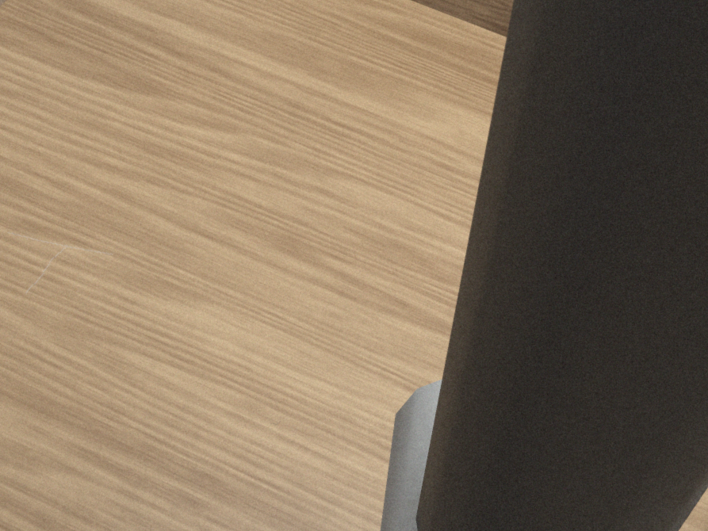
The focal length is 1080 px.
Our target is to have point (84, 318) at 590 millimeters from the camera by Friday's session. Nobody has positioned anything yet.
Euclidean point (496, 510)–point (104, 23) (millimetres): 492
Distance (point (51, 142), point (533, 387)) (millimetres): 449
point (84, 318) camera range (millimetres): 523
